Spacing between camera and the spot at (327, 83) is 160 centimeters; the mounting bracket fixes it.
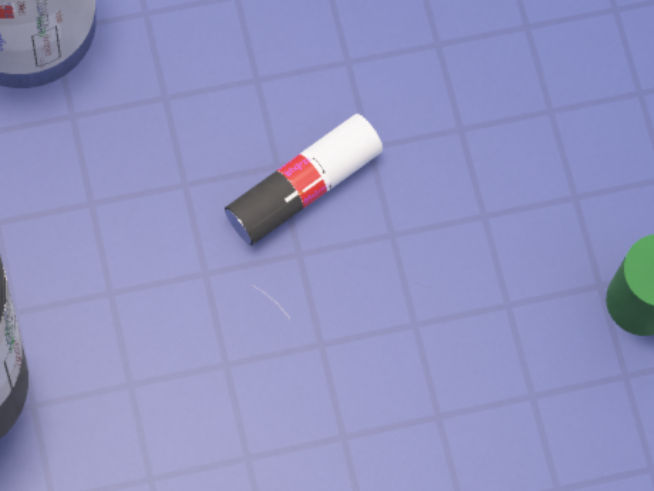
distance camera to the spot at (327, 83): 160 centimeters
